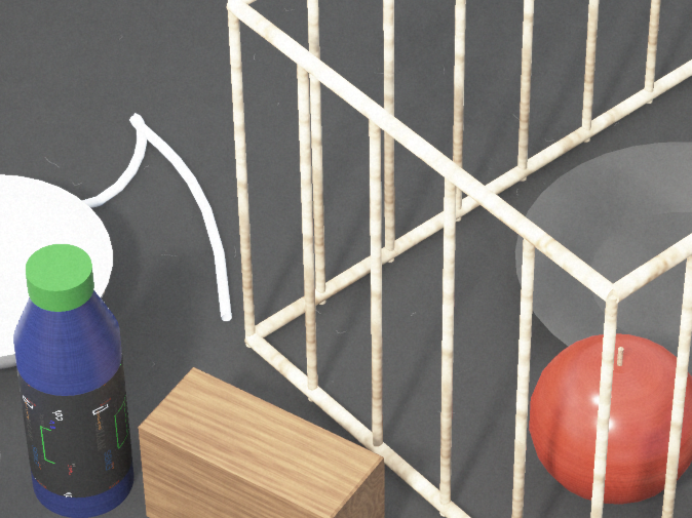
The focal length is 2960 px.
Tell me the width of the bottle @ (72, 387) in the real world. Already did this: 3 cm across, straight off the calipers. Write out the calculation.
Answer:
True span ≈ 3.0 cm (as stated)
Answer: 3.0 cm
